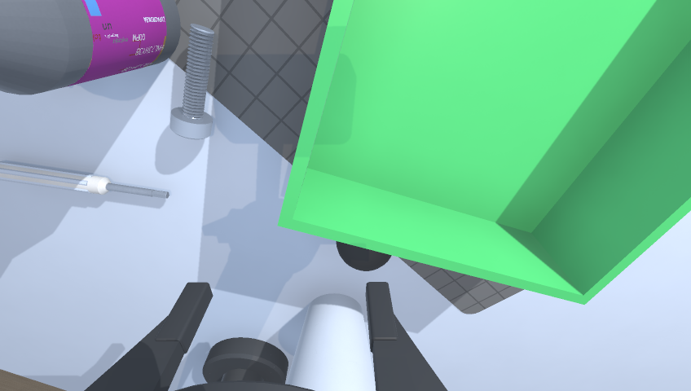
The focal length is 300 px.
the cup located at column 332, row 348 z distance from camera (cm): 22
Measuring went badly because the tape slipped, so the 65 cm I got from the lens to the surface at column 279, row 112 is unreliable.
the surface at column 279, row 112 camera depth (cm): 19
